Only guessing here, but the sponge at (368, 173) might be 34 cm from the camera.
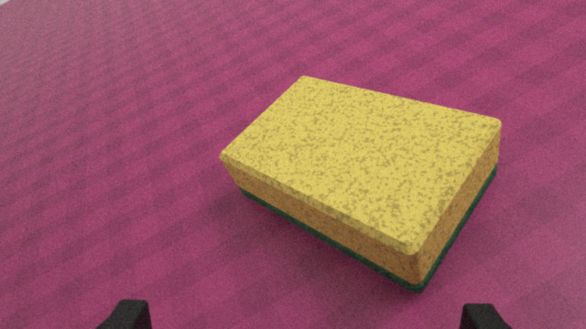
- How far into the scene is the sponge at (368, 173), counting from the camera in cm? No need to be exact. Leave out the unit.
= 12
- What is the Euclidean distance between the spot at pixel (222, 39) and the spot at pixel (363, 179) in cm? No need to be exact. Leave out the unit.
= 22
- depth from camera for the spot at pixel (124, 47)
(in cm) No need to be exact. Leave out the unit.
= 36
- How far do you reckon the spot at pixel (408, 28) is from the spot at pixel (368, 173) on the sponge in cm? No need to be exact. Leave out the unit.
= 14
